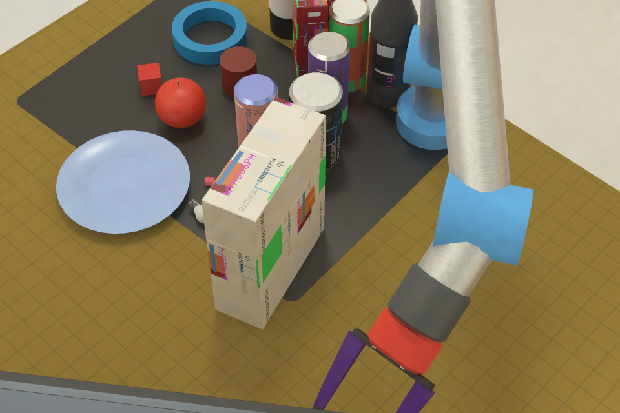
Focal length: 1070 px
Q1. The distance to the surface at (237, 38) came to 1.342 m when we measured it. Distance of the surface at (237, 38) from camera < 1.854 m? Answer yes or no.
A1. Yes

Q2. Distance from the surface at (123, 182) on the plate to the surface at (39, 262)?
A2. 0.135 m

